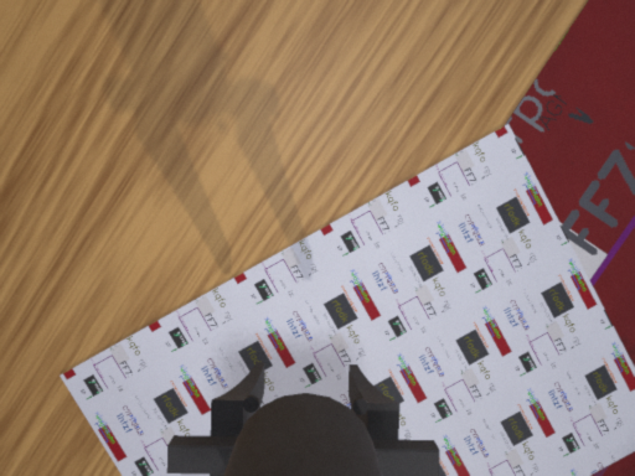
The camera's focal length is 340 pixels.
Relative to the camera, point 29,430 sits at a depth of 20.3 centimetres.
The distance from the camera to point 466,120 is 19.7 centimetres.
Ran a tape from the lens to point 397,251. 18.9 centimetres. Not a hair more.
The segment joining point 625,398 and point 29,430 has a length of 33.7 centimetres.
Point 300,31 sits 18.3 centimetres from the camera.
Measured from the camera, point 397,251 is 18.9 centimetres away.
